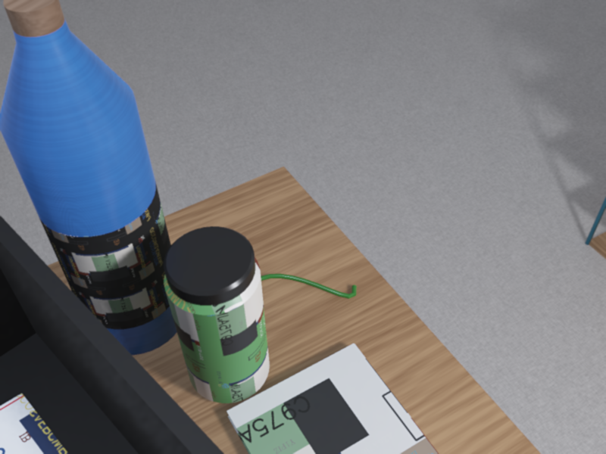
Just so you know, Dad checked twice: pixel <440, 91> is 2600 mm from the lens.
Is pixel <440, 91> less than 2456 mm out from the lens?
no
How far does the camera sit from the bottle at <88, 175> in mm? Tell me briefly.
Depth: 468 mm.
